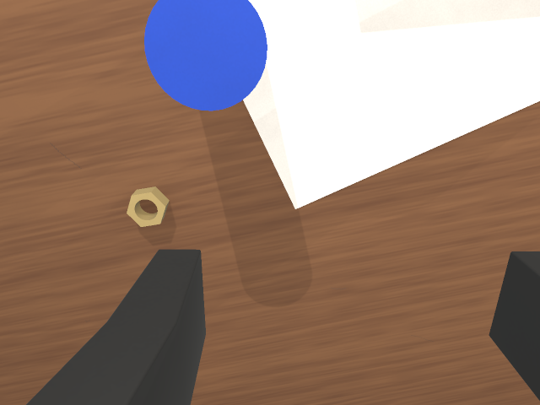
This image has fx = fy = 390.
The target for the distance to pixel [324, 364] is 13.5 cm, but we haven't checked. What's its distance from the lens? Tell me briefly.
Estimated at 27.4 cm.

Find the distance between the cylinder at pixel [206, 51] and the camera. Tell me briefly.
Approximately 12.7 cm.

